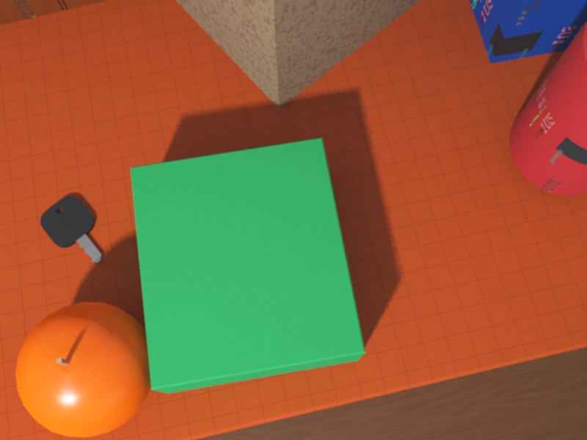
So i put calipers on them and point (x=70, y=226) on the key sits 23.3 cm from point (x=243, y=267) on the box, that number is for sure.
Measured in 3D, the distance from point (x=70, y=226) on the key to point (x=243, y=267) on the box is 23.3 cm.
